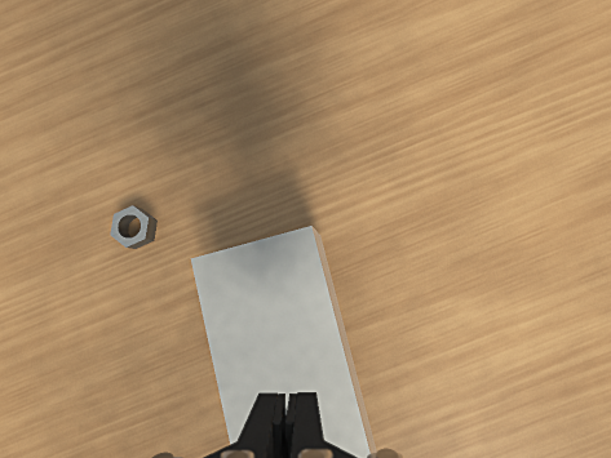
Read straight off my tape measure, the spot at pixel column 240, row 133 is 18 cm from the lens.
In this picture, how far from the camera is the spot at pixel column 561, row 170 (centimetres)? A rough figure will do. 16
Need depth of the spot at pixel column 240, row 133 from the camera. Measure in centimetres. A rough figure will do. 18
